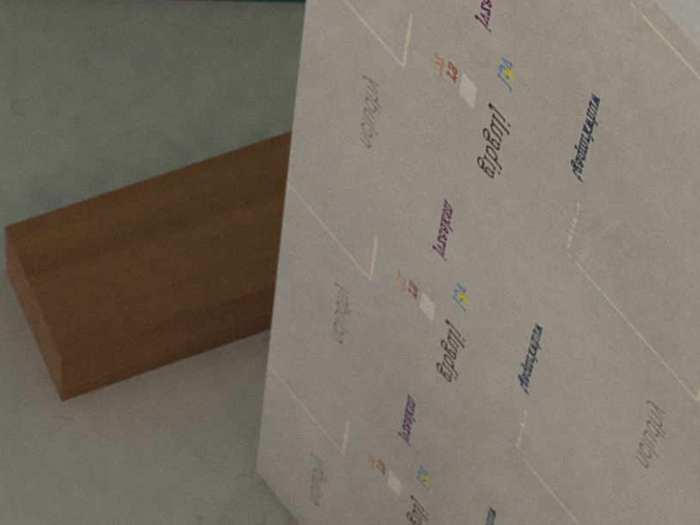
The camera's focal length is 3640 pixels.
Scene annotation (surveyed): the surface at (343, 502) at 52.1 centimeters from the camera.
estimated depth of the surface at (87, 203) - 55.1 centimeters
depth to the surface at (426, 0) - 40.2 centimeters
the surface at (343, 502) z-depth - 52.1 centimeters
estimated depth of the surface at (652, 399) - 41 centimeters
